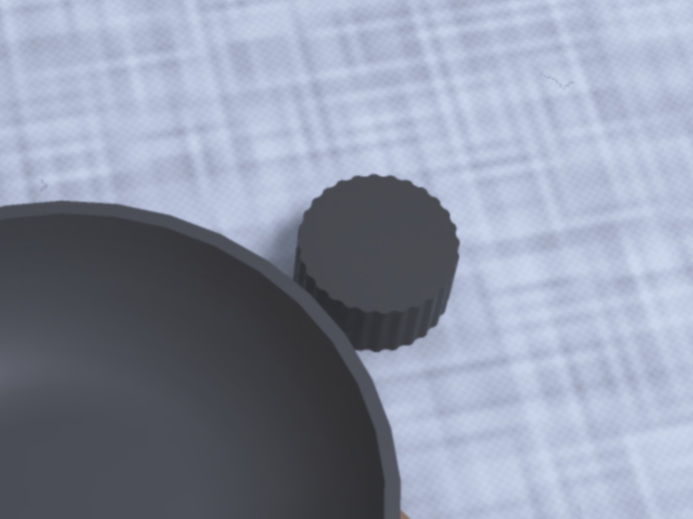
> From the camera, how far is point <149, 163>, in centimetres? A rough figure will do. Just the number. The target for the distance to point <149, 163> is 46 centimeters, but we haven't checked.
47
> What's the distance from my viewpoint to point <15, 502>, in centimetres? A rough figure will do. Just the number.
42
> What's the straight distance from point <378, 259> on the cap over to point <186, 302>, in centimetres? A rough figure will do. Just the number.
4
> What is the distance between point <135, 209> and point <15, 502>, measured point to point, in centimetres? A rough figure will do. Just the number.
6
